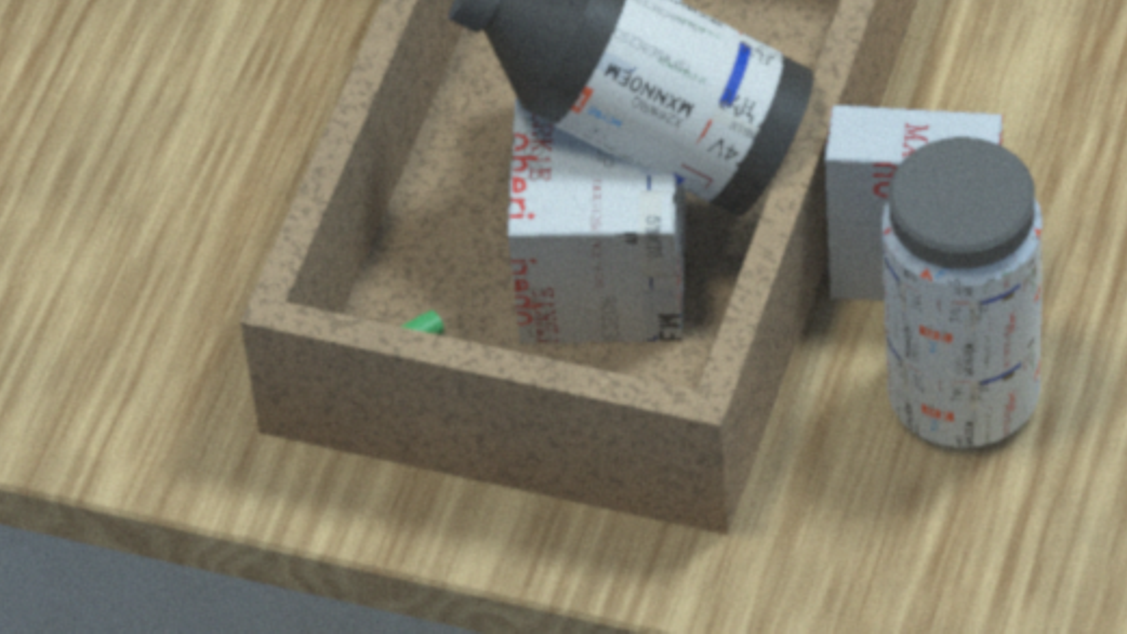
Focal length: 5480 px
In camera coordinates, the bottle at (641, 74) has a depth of 2.21 m.
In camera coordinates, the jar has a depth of 2.15 m.
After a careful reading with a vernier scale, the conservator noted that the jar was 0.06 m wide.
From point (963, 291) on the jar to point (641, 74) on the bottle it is 0.16 m.
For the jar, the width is 0.06 m.
